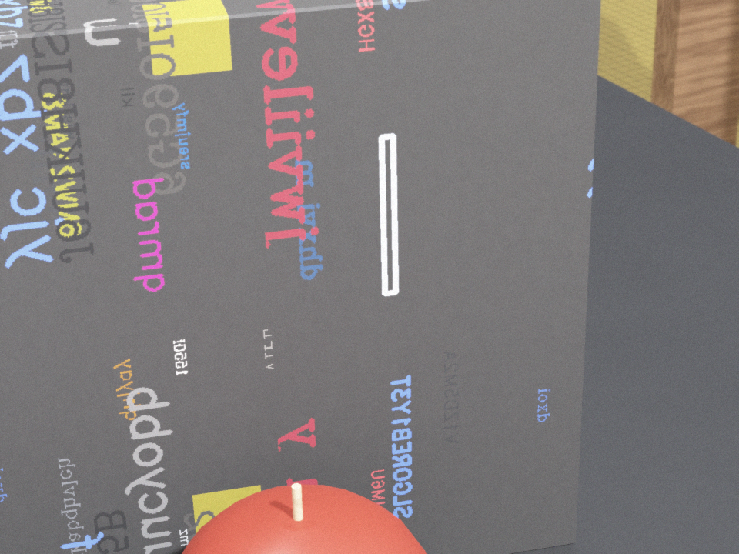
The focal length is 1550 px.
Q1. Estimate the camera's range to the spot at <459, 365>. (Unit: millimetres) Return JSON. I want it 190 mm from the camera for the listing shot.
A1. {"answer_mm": 465}

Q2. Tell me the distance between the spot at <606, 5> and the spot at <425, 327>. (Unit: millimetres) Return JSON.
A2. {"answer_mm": 3627}

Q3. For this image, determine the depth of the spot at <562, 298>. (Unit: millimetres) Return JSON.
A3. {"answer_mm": 462}

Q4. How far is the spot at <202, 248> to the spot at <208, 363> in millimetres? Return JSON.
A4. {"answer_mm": 37}

